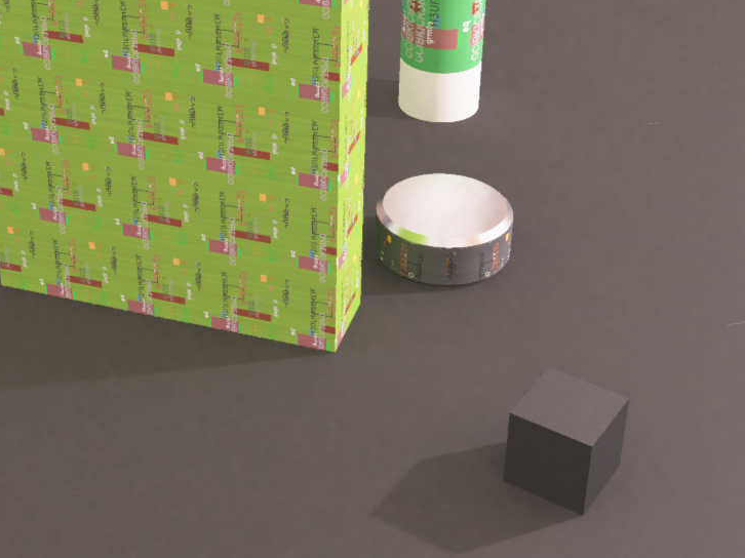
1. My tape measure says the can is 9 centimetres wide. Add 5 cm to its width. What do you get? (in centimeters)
14 cm.
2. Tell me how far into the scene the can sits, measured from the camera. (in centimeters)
Roughly 95.3 cm.
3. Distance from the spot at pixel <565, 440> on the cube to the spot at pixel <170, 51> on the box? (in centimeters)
Roughly 30.9 cm.
